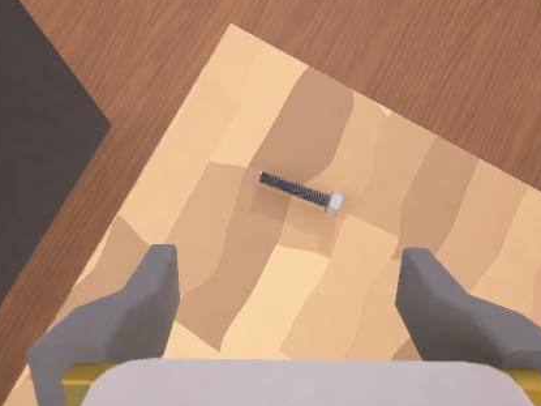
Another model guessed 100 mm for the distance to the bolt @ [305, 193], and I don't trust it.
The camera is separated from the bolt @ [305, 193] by 367 mm.
